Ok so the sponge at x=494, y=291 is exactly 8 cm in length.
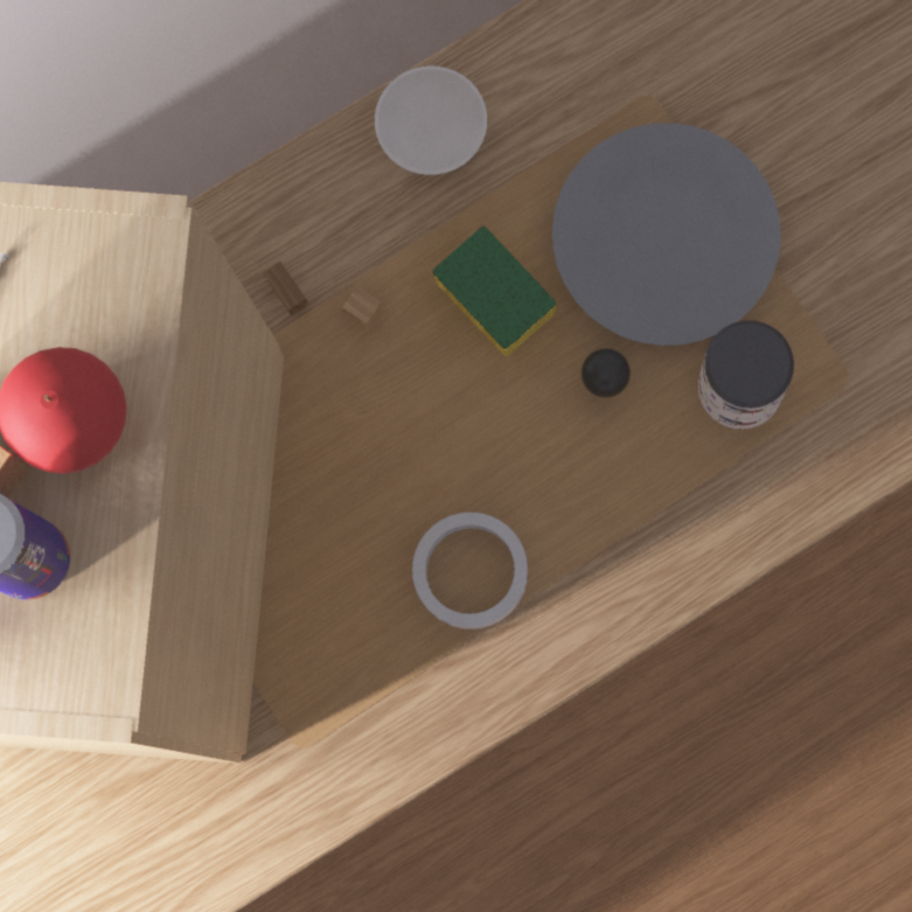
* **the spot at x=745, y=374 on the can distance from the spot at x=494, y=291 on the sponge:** 19 cm
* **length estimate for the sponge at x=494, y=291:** 8 cm
